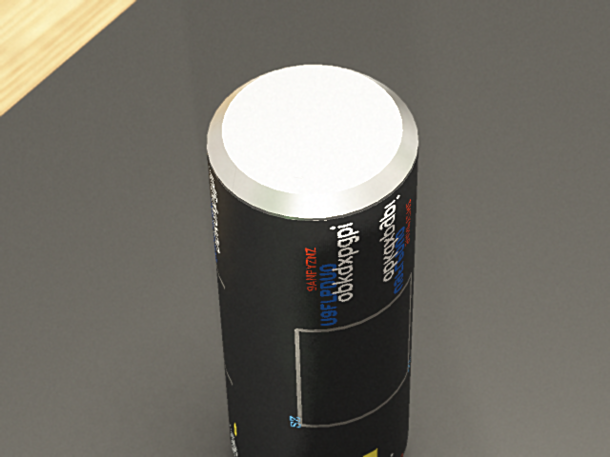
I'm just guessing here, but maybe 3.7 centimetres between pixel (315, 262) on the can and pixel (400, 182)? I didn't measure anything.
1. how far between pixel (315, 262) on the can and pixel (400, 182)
2.9 centimetres
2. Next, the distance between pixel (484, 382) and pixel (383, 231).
About 12.8 centimetres, straight-line.
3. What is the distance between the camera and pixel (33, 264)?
64.1 centimetres from the camera.
